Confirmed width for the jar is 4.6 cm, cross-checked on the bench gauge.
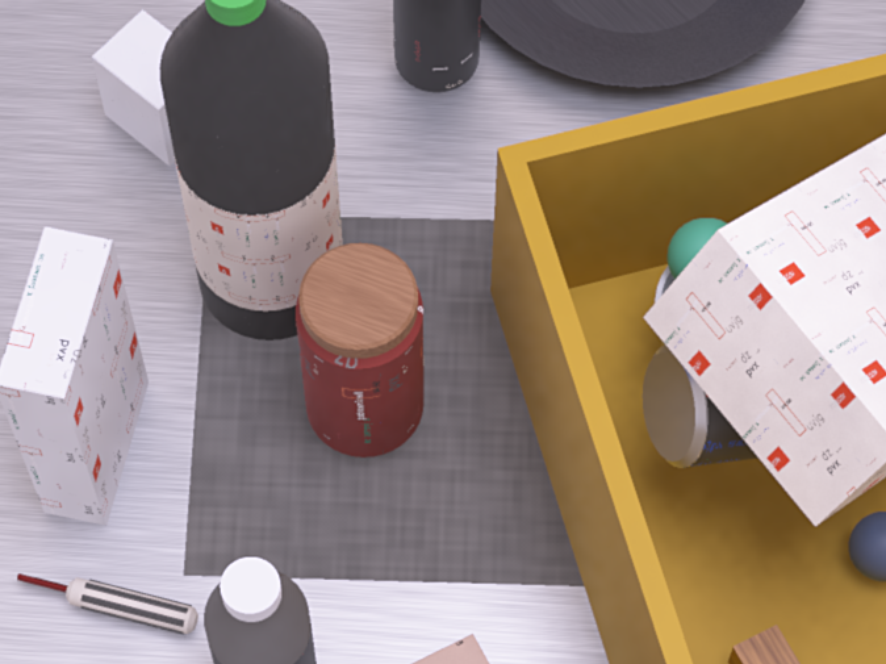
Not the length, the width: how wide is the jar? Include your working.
Physical span = 4.6 cm (from the question)
Answer: 4.6 cm
